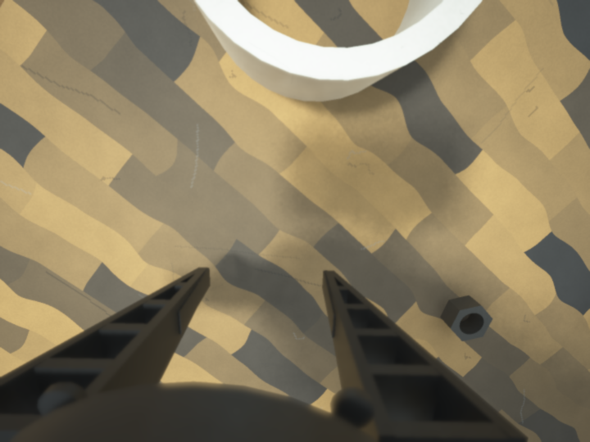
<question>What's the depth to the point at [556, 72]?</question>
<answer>~125 millimetres</answer>
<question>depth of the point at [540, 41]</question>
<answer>~122 millimetres</answer>
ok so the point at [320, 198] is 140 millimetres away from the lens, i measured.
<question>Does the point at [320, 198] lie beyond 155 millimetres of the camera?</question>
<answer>nope</answer>
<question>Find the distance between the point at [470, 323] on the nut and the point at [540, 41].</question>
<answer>~140 millimetres</answer>
